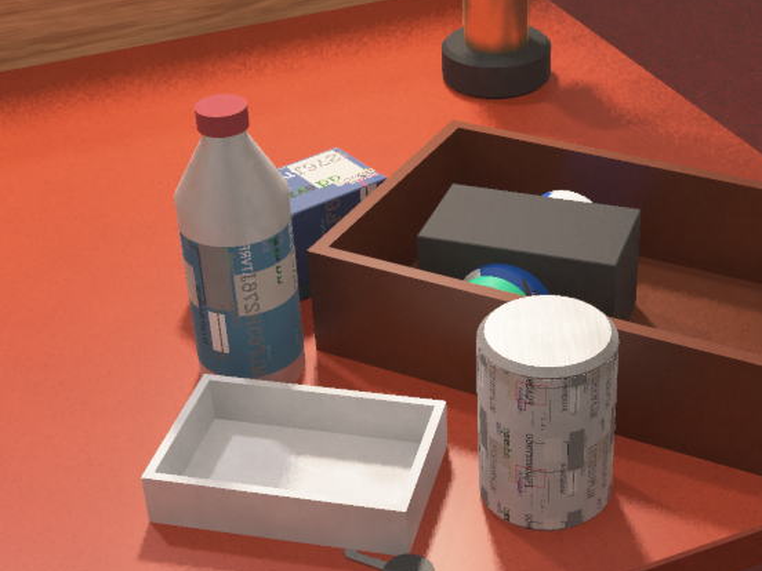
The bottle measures 65 millimetres across.
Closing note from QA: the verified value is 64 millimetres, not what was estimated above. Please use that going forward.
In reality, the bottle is 64 millimetres wide.
